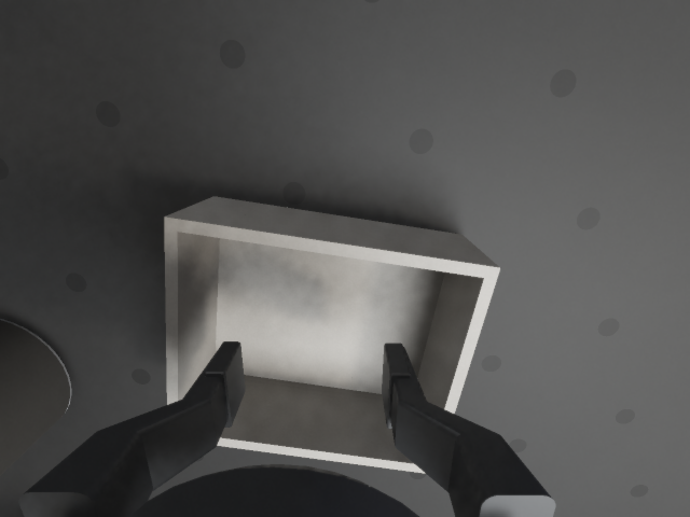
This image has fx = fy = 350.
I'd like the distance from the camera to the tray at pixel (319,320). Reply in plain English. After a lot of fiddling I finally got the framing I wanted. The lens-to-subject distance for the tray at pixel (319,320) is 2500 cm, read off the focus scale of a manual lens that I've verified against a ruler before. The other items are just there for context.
That 2500 cm doesn't fit this picture. I'd estimate 15.7 cm.
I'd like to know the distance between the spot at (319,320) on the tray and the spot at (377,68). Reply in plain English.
10.4 cm or so.
